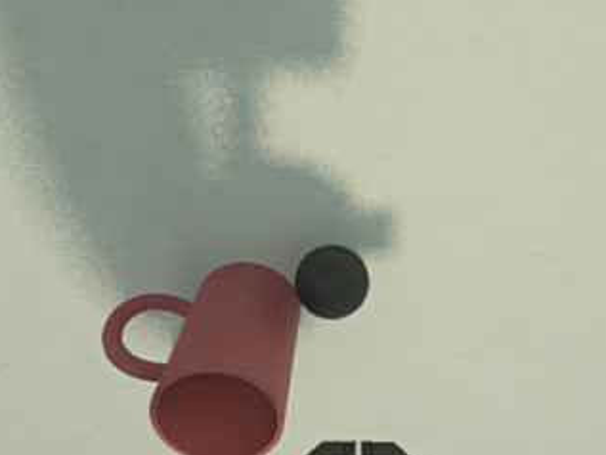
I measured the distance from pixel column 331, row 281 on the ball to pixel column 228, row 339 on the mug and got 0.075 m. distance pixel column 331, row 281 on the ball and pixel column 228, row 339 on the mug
0.075 m
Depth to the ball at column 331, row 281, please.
About 0.378 m
